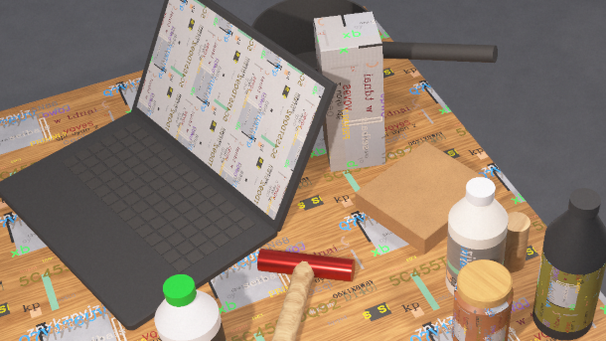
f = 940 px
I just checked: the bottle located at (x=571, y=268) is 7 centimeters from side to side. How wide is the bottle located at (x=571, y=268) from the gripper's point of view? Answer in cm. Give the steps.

Real size ~ 7.0 cm (given)
So the width is 7.0 cm.
